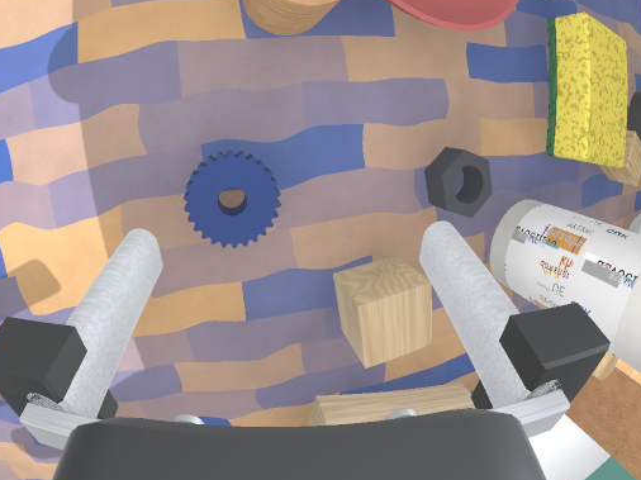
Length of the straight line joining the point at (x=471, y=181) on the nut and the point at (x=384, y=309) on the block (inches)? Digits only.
3.4
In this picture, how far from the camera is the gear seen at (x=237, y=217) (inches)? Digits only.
5.7
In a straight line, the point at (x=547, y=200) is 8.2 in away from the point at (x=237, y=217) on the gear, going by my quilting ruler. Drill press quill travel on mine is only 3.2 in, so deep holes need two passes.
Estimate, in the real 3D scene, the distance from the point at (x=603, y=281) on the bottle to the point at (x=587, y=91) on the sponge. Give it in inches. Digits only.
4.5
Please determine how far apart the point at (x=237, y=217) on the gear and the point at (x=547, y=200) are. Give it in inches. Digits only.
8.2
